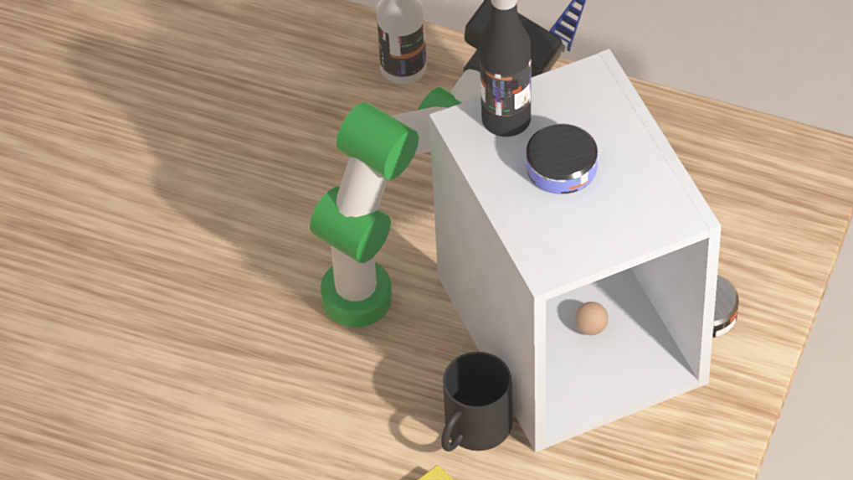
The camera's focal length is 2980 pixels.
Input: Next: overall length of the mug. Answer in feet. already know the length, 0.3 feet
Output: 0.3 feet.
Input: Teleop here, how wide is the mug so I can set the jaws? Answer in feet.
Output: Around 0.2 feet.
